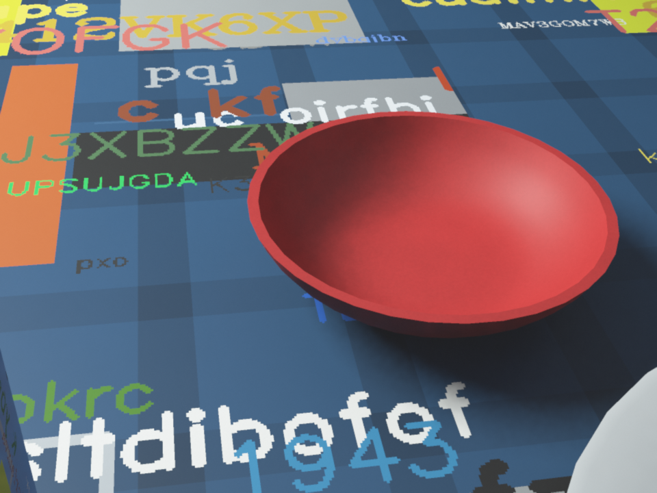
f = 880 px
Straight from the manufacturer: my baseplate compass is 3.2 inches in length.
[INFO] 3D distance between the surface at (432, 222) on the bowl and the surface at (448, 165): 0.9 inches
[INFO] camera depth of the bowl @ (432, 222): 10.7 inches
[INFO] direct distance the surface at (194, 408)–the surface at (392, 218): 3.6 inches
